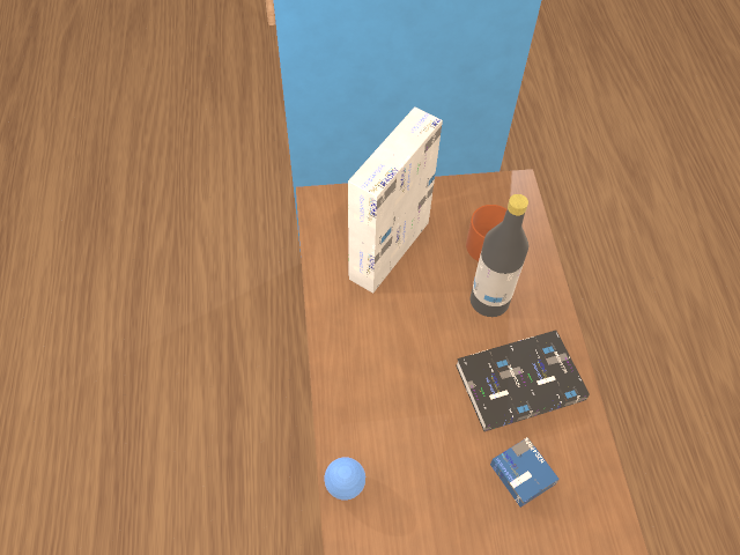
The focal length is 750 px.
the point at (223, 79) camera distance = 2639 mm
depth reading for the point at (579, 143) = 2502 mm
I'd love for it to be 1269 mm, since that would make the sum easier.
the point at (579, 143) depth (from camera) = 2502 mm
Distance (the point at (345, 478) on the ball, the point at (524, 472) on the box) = 294 mm
